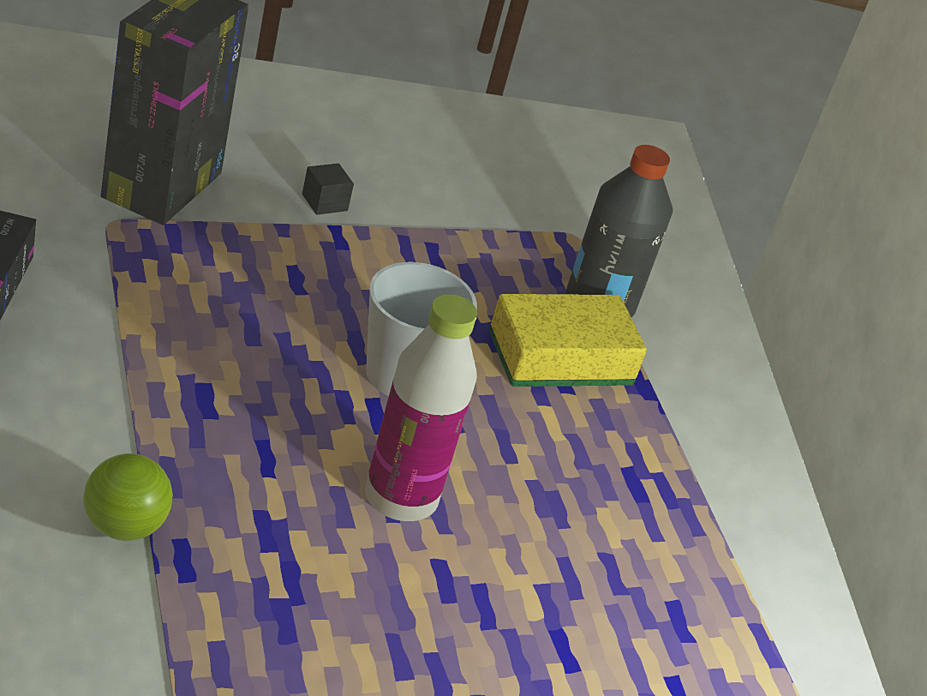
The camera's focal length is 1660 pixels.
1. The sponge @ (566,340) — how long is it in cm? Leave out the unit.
12
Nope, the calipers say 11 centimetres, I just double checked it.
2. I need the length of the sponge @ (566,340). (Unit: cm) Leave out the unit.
11
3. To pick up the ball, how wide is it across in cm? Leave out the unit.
5.1
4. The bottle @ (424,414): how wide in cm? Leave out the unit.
4.8
